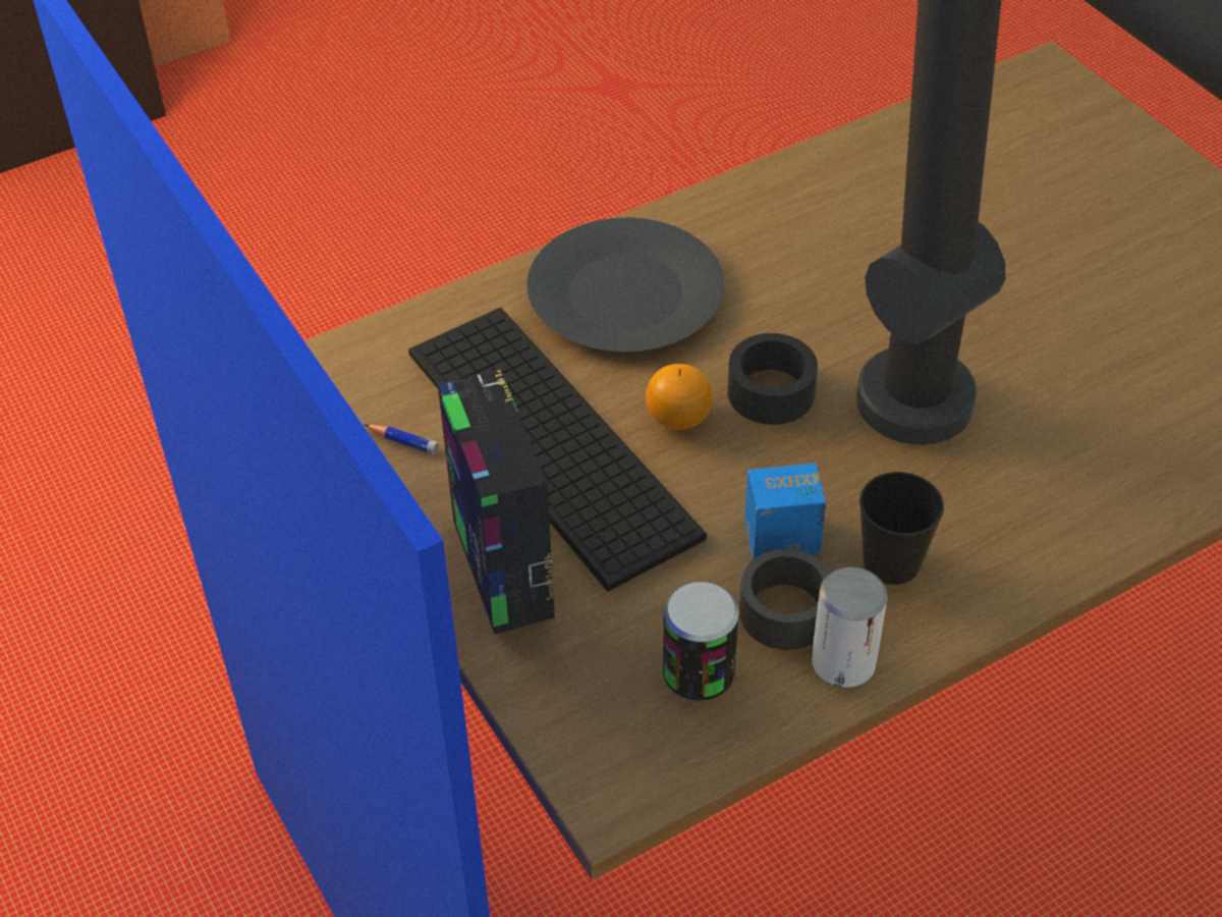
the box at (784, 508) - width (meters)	0.08
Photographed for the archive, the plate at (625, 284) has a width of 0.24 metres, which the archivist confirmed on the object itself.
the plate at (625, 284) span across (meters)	0.24
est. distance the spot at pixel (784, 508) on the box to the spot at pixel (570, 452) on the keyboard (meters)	0.27
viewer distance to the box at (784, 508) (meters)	1.89
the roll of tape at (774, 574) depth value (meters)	1.91
